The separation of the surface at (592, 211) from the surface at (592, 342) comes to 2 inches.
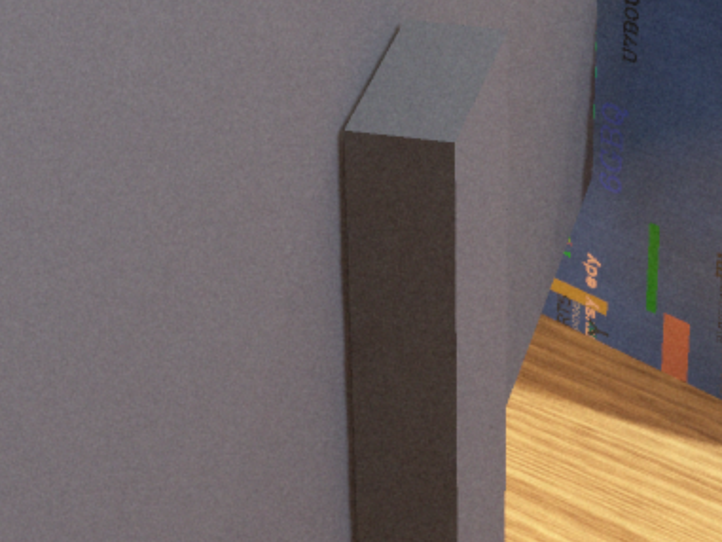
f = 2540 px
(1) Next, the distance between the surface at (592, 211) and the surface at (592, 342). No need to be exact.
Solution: 2 inches.
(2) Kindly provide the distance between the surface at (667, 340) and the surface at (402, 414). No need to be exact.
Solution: 13 inches.
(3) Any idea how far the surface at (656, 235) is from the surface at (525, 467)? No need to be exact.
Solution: 3 inches.
